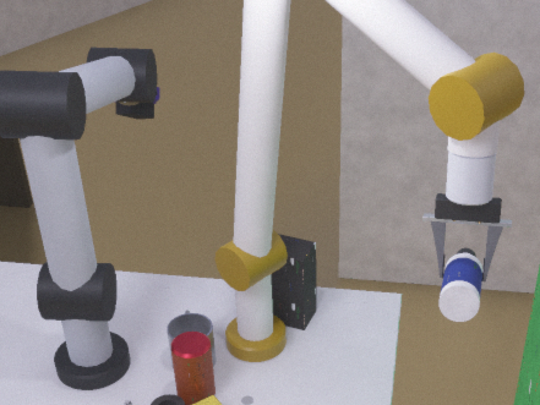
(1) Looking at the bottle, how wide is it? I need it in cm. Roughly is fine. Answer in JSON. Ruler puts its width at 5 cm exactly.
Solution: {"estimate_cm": 5}
